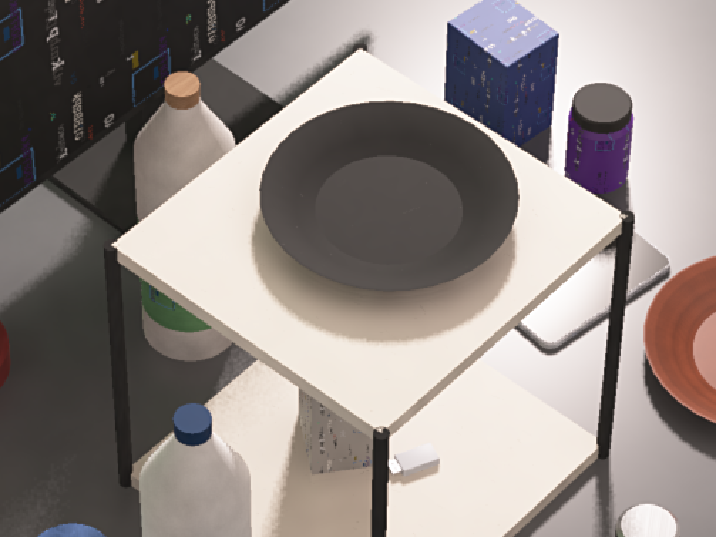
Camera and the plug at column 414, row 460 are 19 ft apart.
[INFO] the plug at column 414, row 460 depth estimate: 19 ft.
